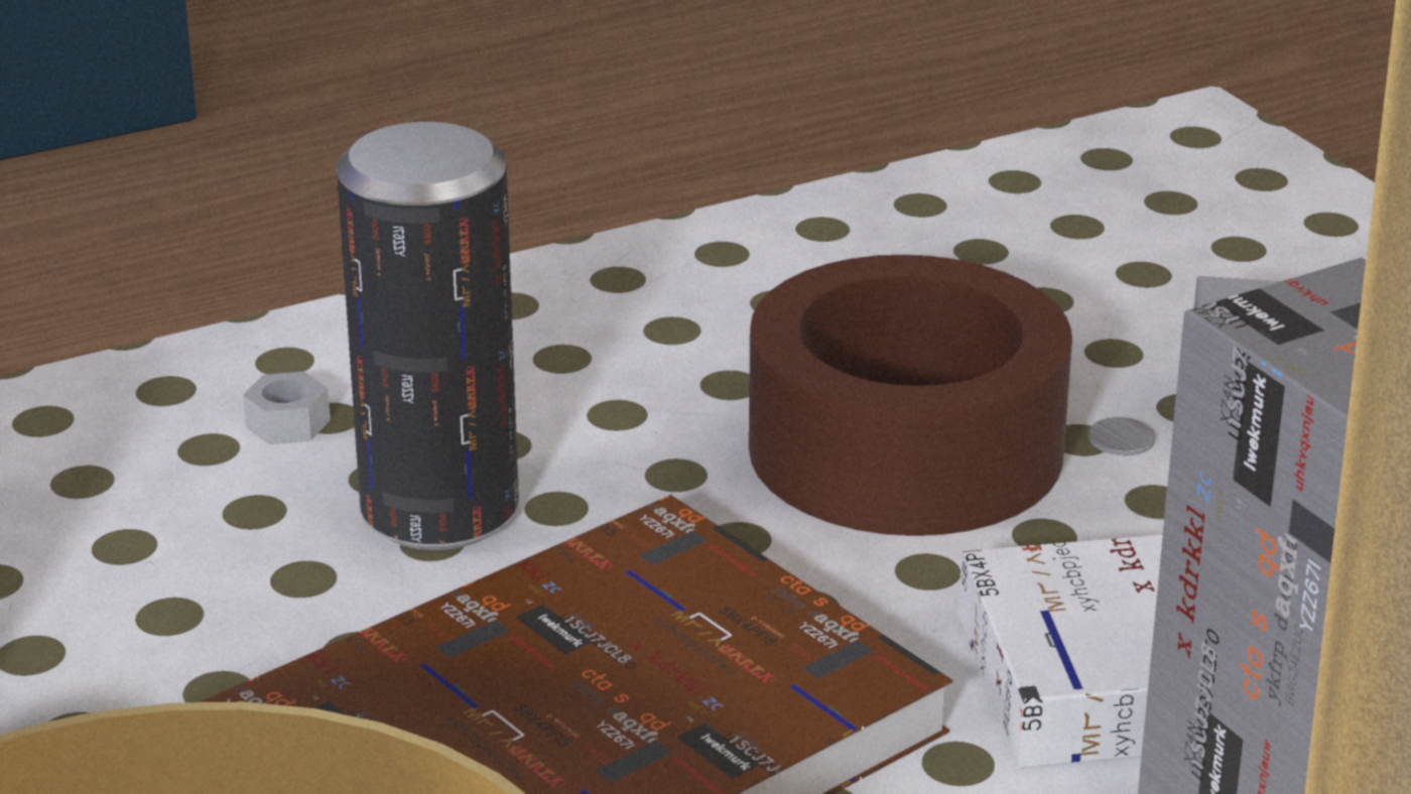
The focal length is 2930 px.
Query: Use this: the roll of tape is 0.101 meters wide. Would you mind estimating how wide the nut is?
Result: 0.027 meters
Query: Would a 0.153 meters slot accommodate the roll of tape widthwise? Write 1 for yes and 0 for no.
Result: 1
